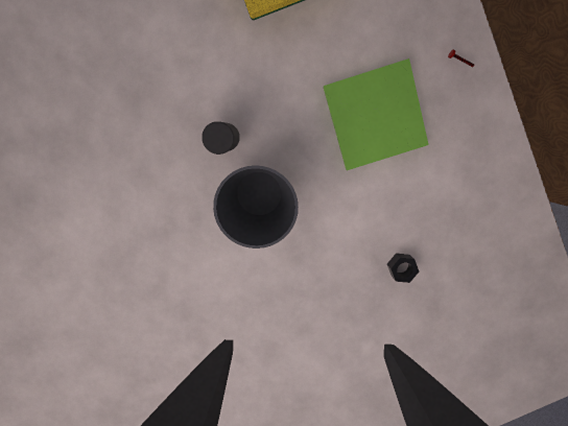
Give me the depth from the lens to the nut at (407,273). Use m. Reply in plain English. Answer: 0.468 meters, roughly.
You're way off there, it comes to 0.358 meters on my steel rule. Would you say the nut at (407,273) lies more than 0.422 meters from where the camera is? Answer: no
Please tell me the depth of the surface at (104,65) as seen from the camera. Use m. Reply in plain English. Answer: 0.315 meters.
